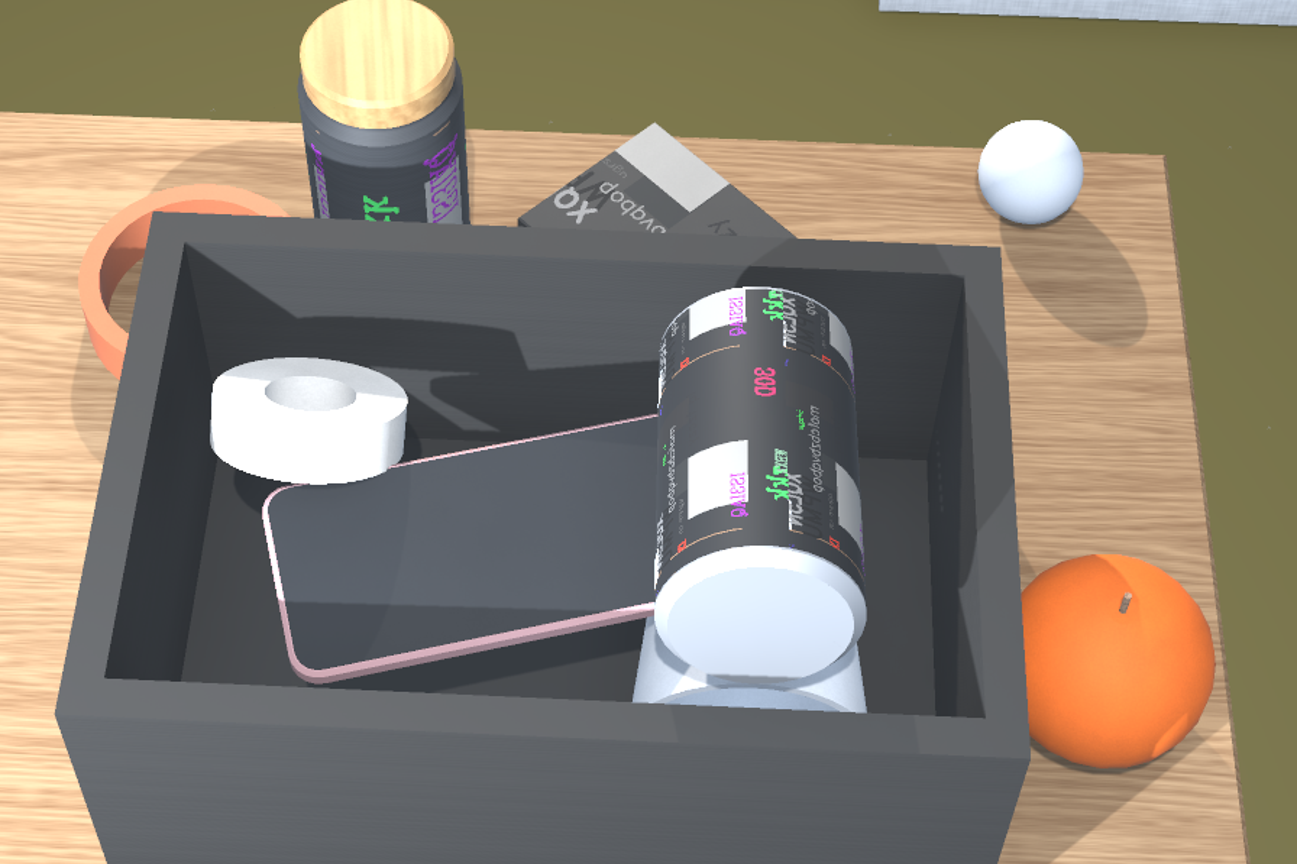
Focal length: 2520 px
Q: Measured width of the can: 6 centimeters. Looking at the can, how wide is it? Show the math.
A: Real size = 6.0 cm (your figure)
So the width is 6.0 cm.
